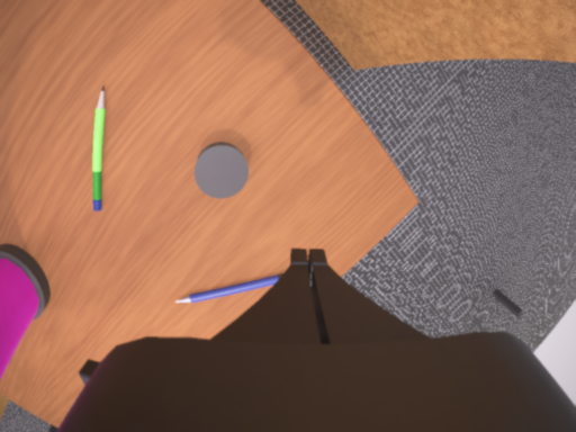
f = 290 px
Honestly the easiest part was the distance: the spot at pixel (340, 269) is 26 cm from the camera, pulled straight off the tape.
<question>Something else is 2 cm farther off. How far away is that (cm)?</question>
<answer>28 cm.</answer>
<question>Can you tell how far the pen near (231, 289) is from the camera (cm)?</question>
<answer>23.3 cm.</answer>
